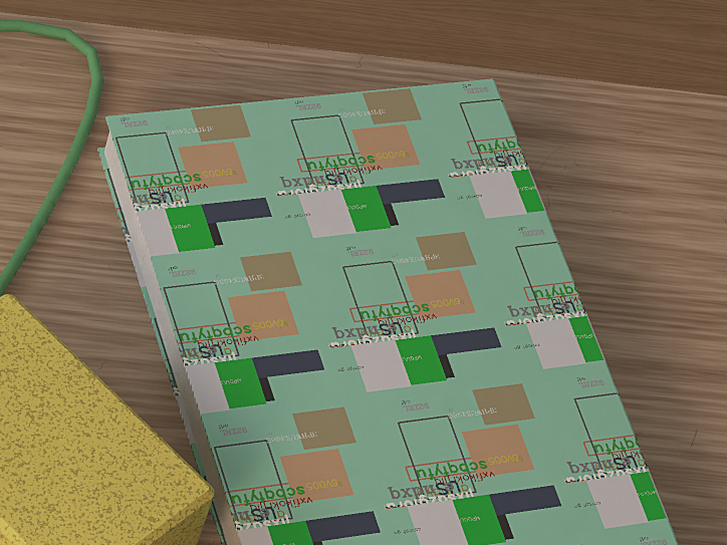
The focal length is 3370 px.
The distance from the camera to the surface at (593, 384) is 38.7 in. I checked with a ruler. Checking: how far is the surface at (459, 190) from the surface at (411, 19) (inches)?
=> 45.4
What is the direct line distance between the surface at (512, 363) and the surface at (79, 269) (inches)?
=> 5.1
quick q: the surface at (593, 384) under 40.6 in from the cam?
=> Yes.
